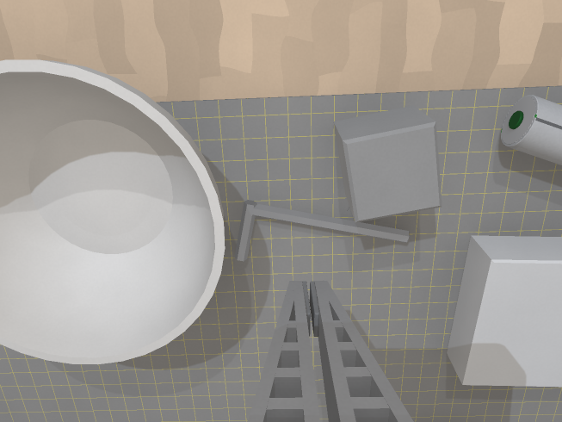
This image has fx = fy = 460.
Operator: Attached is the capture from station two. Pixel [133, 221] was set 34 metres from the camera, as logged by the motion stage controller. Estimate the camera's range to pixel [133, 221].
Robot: I think there's been a mix-up: it looks like 0.18 metres, not 34 metres.
